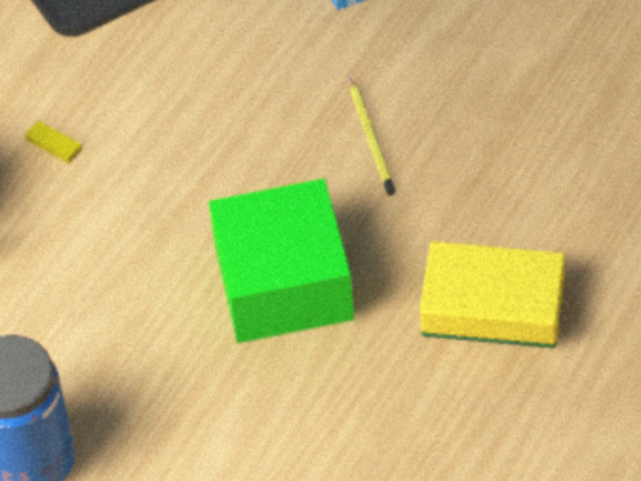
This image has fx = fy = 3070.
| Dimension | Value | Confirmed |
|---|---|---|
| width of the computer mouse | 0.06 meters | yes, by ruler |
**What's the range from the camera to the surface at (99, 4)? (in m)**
2.8

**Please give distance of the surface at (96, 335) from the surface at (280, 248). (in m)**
0.18

